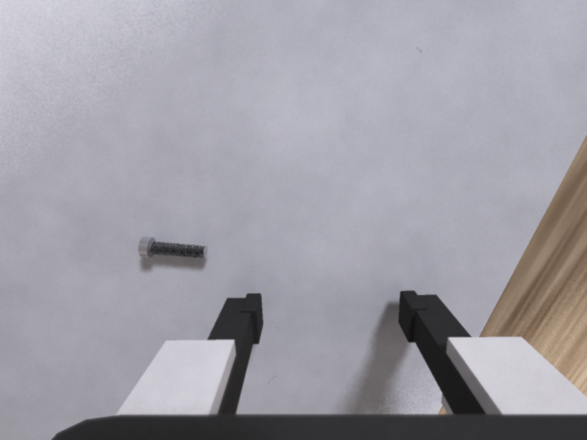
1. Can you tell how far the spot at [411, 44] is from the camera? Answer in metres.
0.122
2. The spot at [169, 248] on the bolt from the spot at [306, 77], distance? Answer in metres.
0.094
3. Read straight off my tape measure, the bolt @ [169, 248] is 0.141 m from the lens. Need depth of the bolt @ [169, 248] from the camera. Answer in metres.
0.141
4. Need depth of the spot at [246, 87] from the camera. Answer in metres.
0.128
